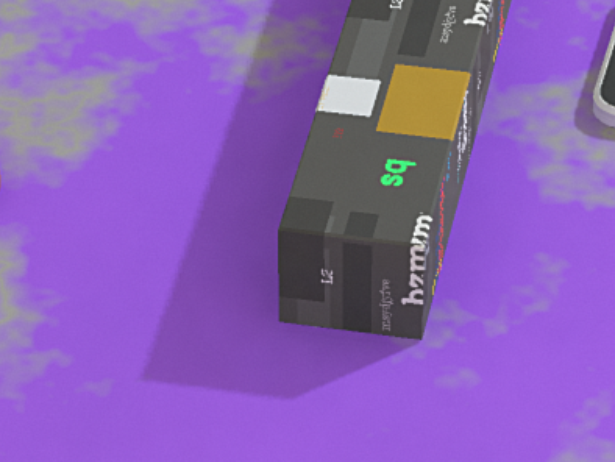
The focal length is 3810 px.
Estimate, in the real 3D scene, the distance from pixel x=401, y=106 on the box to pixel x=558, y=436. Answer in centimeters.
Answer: 12.3 centimetres.
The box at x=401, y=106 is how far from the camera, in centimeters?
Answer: 117.7 centimetres.
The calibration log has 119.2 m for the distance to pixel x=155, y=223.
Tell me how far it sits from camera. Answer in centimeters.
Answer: 119.2 m can't be right. It looks like about 119.2 centimetres.
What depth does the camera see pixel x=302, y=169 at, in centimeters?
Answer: 115.3 centimetres.
